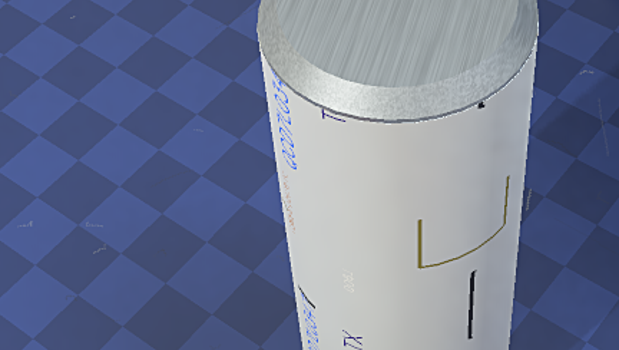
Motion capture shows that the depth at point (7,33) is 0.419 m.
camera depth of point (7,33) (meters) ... 0.419
